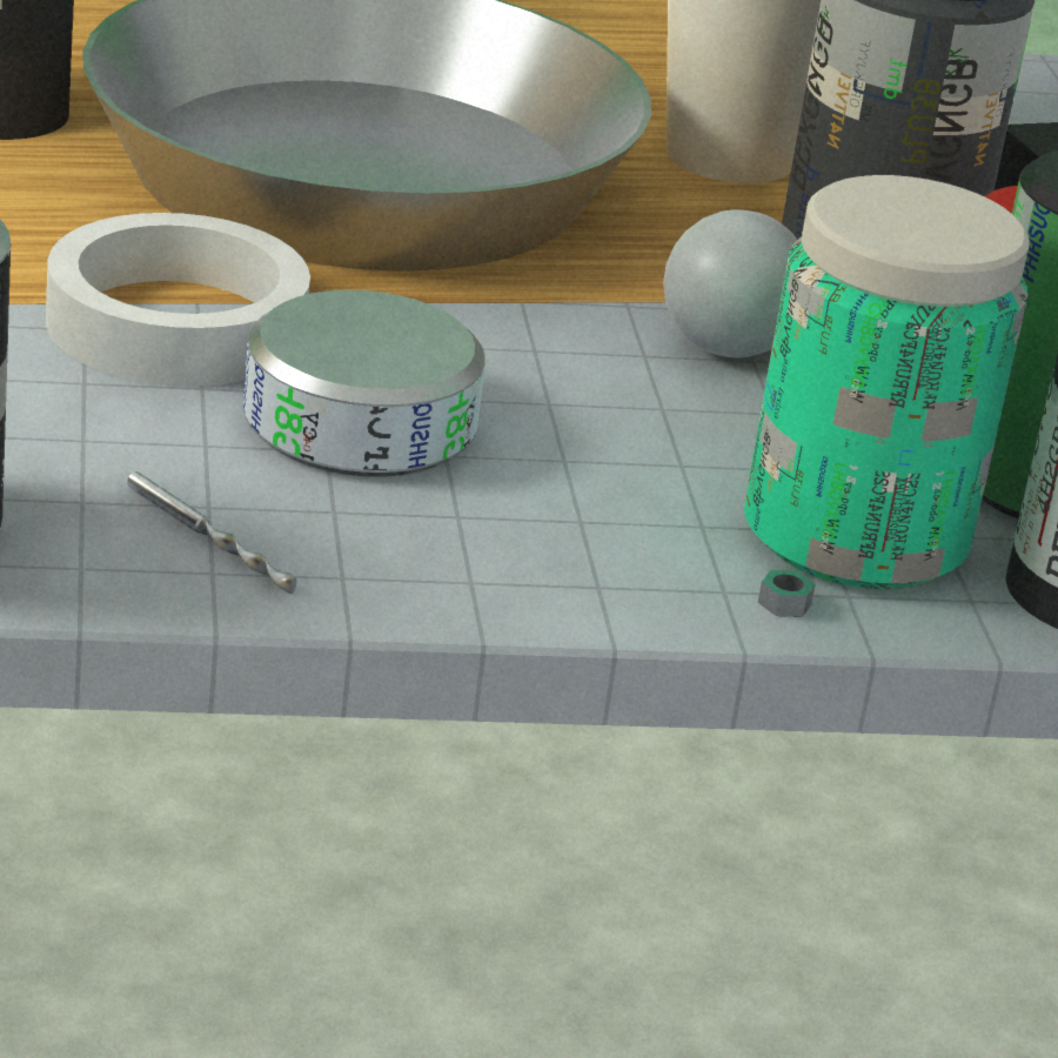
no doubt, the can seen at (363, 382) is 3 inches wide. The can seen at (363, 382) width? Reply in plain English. For the can seen at (363, 382), the width is 3 inches.
